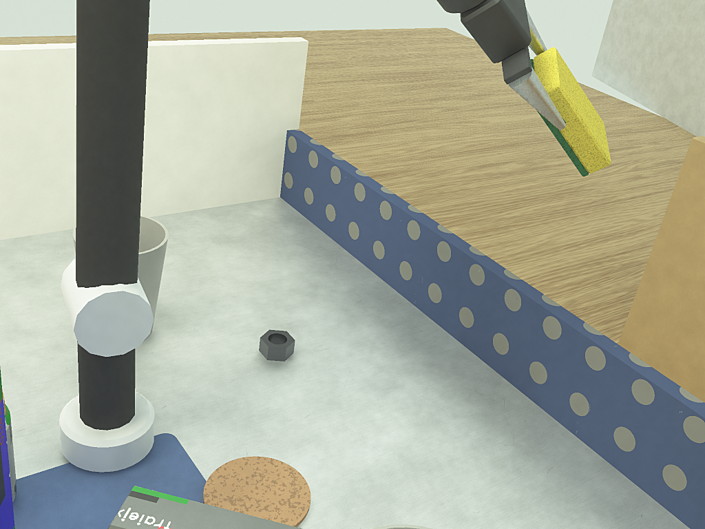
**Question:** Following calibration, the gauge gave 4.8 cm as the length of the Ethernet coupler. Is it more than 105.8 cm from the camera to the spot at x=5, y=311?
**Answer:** no

